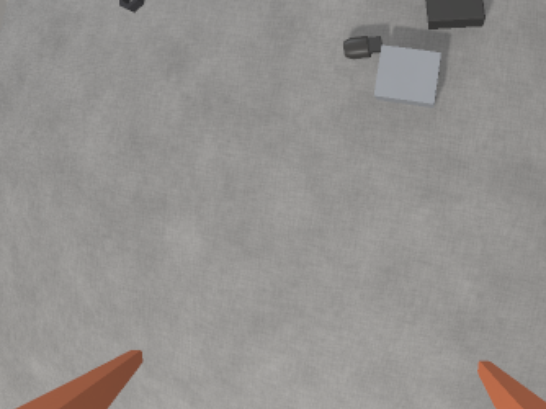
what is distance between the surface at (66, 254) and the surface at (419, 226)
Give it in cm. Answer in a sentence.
A straight line from the surface at (66, 254) to the surface at (419, 226) would be 40.5 centimetres long.
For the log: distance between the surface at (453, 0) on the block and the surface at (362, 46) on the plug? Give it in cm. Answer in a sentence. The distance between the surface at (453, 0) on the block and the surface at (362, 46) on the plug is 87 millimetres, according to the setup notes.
As the crow flies, the surface at (453, 0) on the block to the surface at (362, 46) on the plug is 8.7 centimetres.
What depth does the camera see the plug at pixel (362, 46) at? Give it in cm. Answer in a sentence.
The z-distance from the camera to the plug at pixel (362, 46) is 35.3 centimetres.
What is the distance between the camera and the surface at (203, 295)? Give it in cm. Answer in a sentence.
The z-distance from the camera to the surface at (203, 295) is 44 centimetres.
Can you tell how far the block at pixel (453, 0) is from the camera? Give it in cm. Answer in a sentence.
The block at pixel (453, 0) has a depth from the camera of 31.6 centimetres.
